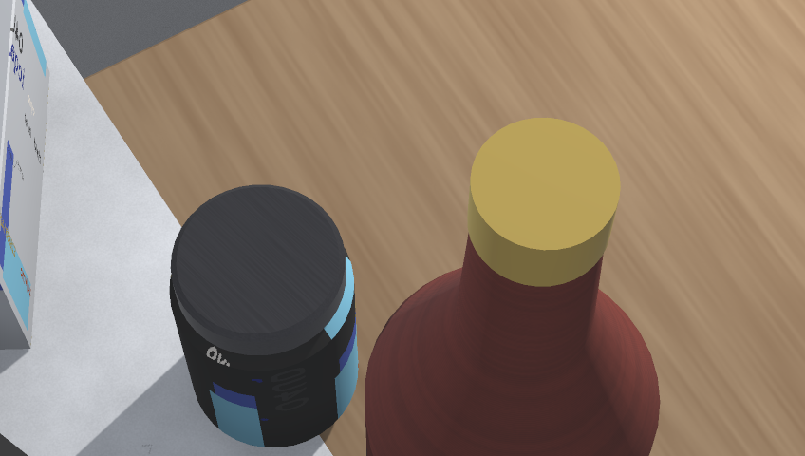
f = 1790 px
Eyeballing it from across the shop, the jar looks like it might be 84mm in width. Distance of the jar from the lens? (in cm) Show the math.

True size ≈ 5.9 cm
Opposite edges: (175, 320), (355, 311)
Apparent size = √((355 - 175)² + (320 - 311)²) = 180 px
Depth = focal length × true size / apparent size = 1790 × 5.9 / 180 = 58.7 cm
